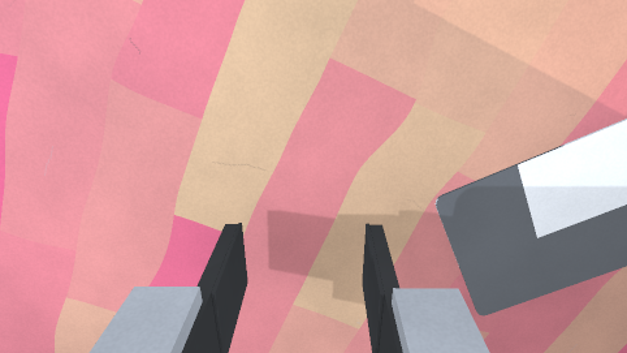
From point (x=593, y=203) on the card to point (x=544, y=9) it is 2.5 inches.
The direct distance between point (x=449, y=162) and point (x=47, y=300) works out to 5.8 inches.
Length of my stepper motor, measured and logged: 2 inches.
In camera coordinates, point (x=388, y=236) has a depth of 4.9 inches.
